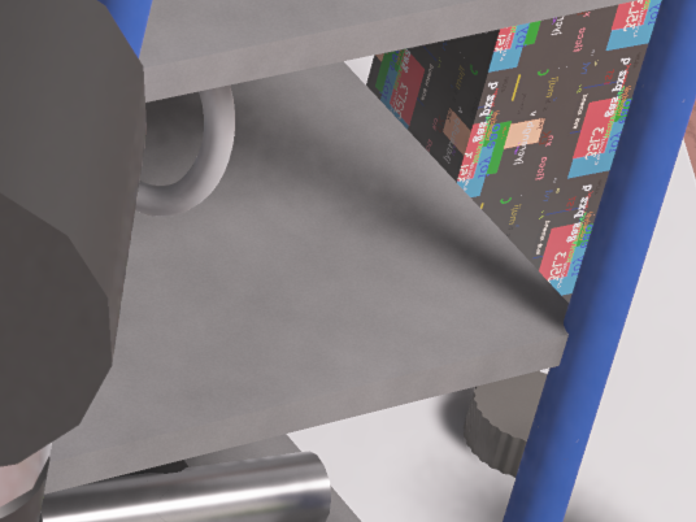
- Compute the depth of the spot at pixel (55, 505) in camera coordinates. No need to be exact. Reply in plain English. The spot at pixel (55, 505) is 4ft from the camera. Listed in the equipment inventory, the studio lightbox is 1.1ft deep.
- The depth at the spot at pixel (55, 505) is 4ft.
